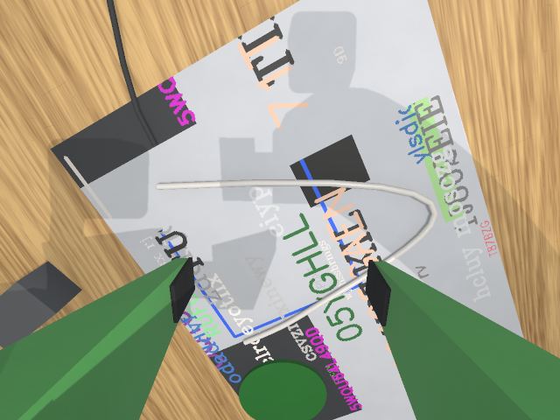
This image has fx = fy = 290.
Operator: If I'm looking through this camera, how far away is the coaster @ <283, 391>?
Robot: Approximately 29.6 cm.
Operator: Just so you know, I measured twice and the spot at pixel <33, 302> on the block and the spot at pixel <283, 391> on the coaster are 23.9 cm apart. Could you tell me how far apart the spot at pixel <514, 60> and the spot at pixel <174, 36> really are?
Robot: I get 23.6 cm.
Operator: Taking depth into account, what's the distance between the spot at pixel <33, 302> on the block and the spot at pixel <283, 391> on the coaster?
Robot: Using the given value, 23.9 cm.
